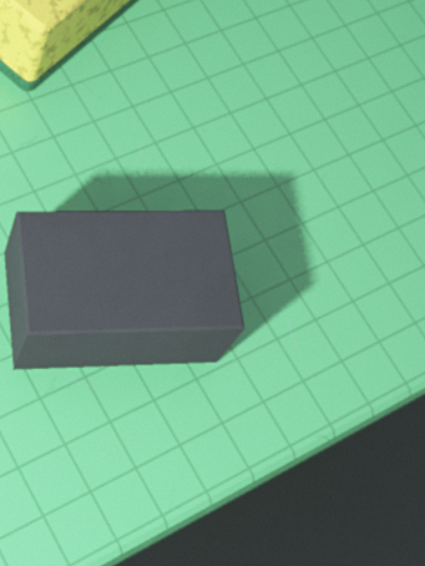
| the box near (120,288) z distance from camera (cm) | 37 |
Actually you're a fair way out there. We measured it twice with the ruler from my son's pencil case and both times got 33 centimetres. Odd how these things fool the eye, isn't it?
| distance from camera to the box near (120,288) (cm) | 33 |
